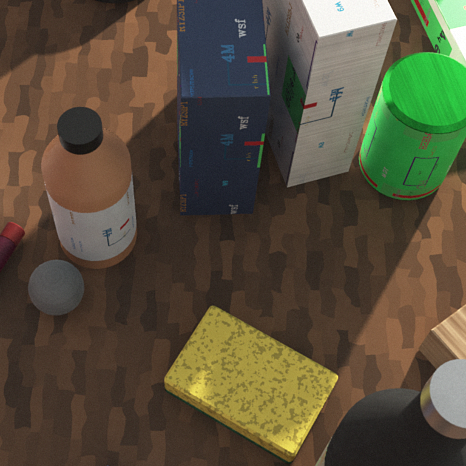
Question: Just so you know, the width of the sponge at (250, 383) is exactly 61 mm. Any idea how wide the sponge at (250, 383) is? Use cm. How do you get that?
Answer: True span = 6.1 cm (given)
Answer: 6.1 cm
